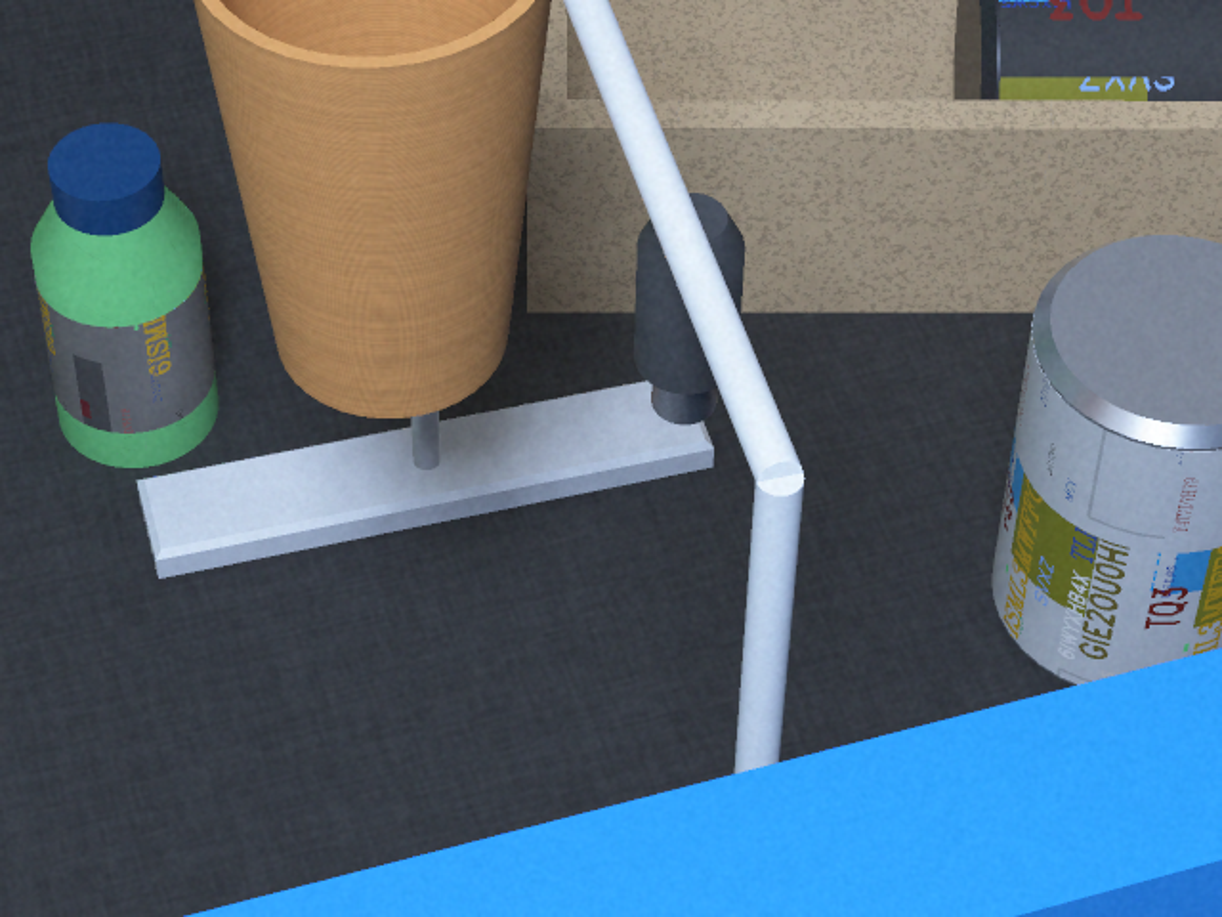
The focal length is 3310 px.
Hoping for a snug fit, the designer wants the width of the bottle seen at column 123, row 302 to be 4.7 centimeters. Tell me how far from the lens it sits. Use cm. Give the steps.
Real span ~ 4.5 cm
Edges: (41, 308), (205, 282)
Span in pixels = sqrt((205 - 41)**2 + (308 - 282)**2) = 166 px
Distance from the camera = focal length * real span / span in pixels = 3310 * 4.5 / 166 = 89.7 cm
